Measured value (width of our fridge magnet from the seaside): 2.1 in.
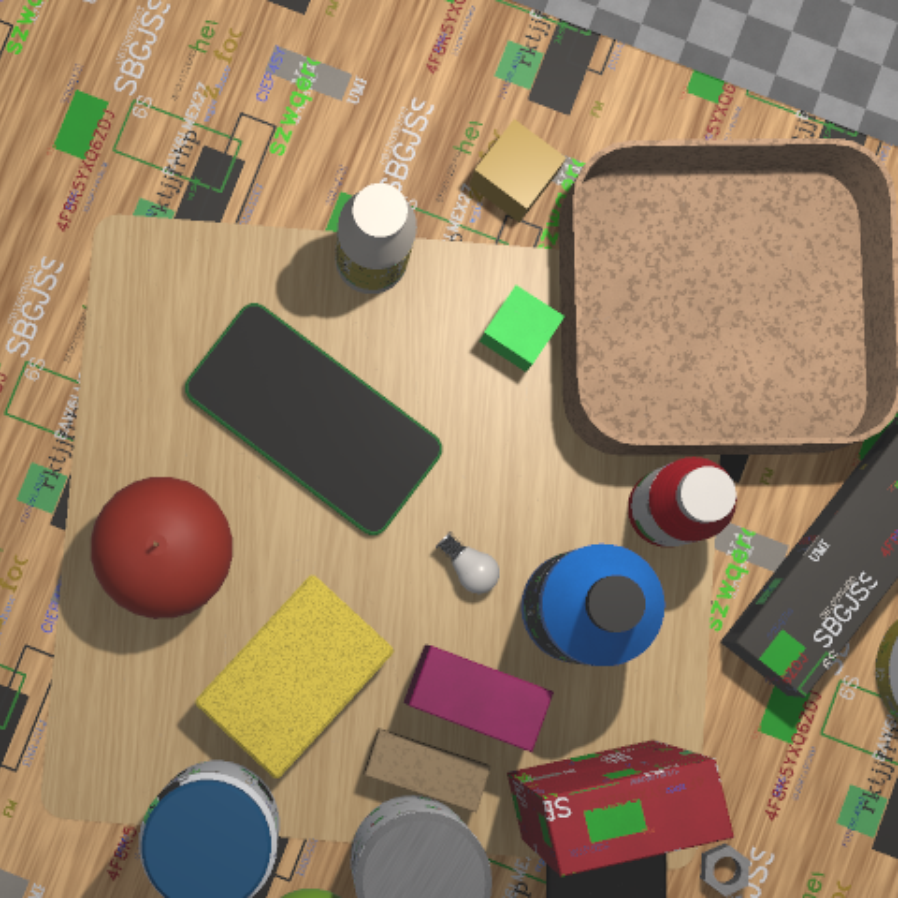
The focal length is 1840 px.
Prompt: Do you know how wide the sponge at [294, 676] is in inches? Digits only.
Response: 2.6

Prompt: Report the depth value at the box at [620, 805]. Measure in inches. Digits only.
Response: 36.8

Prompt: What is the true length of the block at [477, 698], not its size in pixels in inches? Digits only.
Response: 3.1

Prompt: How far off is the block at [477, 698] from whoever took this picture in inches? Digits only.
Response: 41.4

